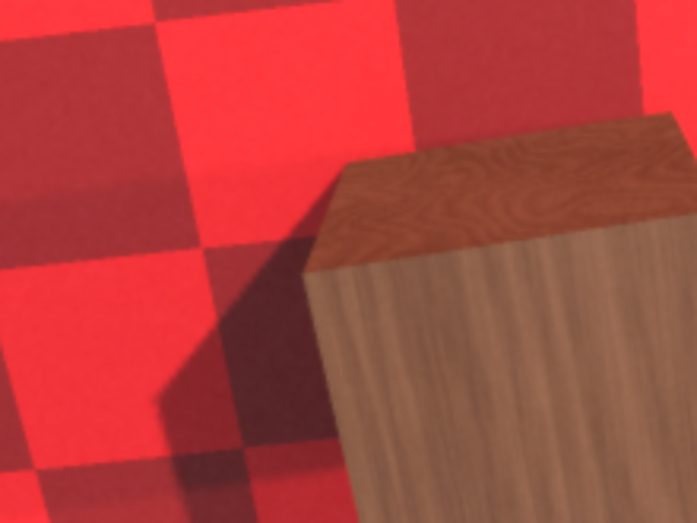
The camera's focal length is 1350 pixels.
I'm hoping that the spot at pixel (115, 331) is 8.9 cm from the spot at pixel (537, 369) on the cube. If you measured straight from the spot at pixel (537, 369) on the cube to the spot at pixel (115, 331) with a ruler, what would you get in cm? Approx. 7.3 cm.
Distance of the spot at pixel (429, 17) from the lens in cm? Approx. 17.2 cm.
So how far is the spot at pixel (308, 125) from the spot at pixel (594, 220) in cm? Approx. 5.3 cm.
